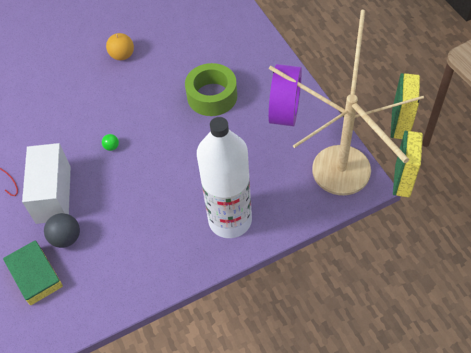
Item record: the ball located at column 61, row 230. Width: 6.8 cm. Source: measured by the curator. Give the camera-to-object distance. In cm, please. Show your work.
True span = 6.8 cm (as stated)
Edges: (44, 230), (79, 230)
Span in the image = 79 − 44 = 35 px
Focal length ≈ 660 px
Depth = focal length × true span / span in the image = 660 × 6.8 / 35 = 128.2 cm
